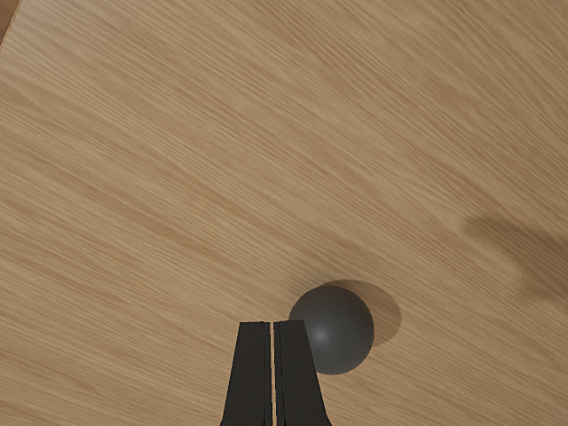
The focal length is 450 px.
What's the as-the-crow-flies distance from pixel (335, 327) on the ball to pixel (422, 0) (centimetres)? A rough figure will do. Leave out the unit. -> 19
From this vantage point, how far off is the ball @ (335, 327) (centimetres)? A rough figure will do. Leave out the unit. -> 27
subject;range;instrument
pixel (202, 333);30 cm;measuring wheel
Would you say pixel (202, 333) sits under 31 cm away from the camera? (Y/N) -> Y
